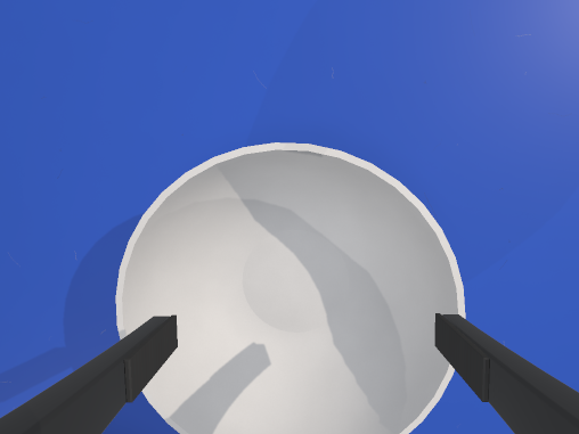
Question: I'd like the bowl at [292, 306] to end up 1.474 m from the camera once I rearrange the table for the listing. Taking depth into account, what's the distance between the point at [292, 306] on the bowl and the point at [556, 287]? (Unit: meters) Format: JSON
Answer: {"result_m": 0.153}

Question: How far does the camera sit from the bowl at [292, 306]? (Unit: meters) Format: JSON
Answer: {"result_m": 0.252}

